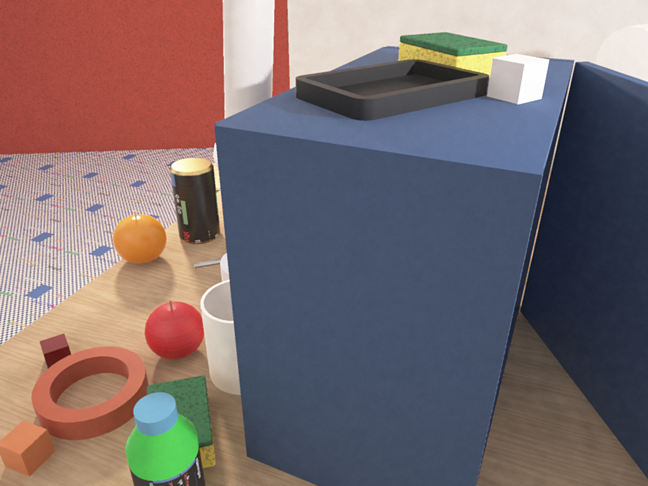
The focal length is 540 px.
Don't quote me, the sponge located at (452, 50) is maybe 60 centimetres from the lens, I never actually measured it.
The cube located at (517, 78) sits 38.9 centimetres from the camera.
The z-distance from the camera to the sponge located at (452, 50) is 44.4 centimetres.
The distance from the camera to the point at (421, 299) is 33.7 centimetres.
